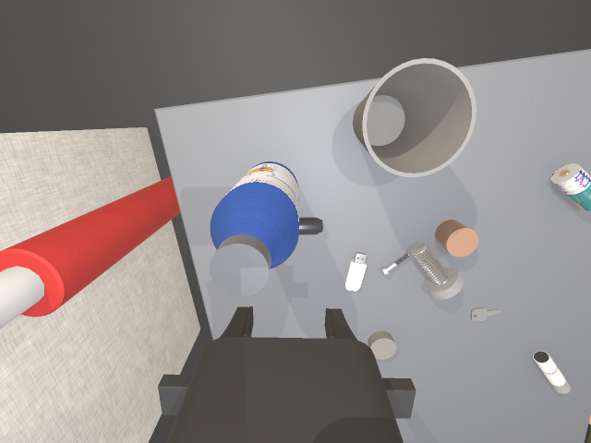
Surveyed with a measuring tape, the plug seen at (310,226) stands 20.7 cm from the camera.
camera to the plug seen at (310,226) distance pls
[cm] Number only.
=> 20.7
